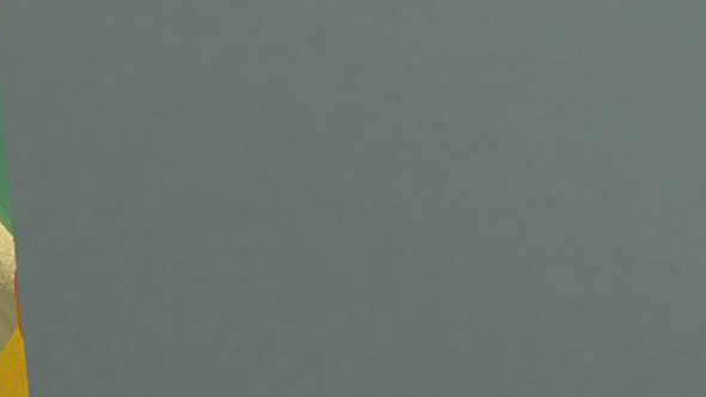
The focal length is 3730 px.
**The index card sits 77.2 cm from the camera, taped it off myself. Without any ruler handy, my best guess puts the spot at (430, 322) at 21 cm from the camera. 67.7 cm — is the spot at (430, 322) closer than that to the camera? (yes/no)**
yes

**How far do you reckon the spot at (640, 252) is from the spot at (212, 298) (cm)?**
6.3 cm

